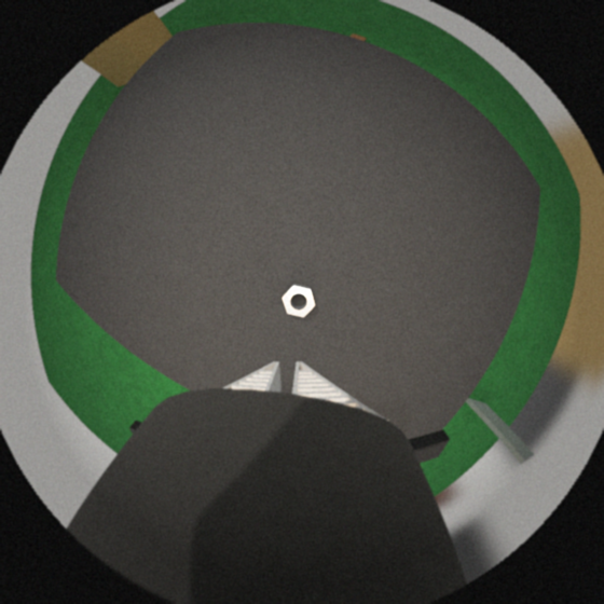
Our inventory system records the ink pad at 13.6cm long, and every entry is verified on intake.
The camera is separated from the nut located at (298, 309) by 28.4cm.
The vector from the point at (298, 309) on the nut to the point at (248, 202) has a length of 17cm.
